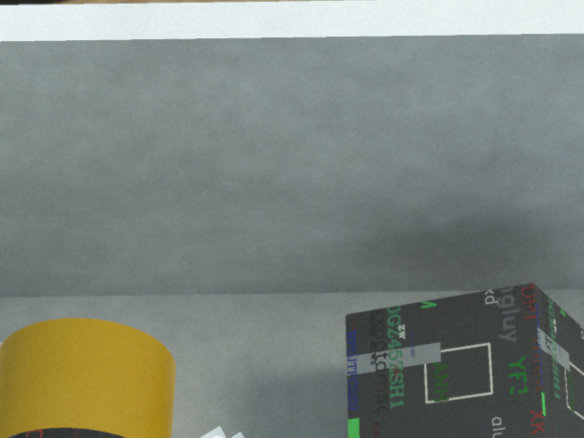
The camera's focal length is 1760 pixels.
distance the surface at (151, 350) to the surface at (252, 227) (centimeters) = 7.6
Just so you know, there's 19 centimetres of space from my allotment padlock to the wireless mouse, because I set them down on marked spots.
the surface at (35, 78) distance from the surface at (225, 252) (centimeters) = 15.5
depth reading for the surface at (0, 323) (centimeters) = 69.3
